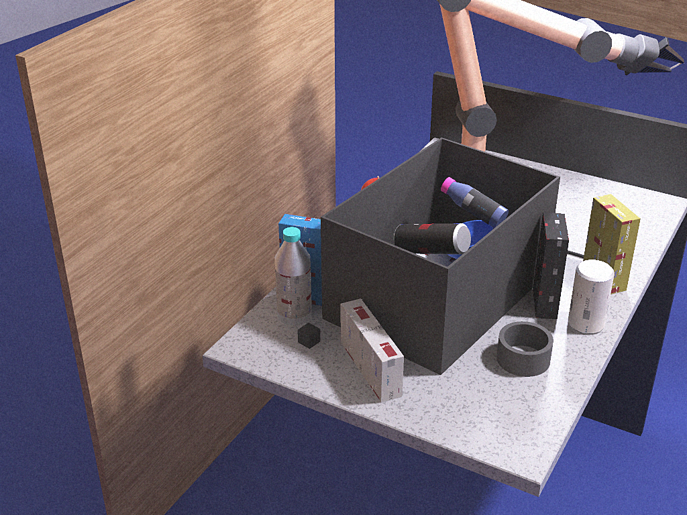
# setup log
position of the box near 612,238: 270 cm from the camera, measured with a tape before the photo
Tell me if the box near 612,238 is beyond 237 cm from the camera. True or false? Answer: True
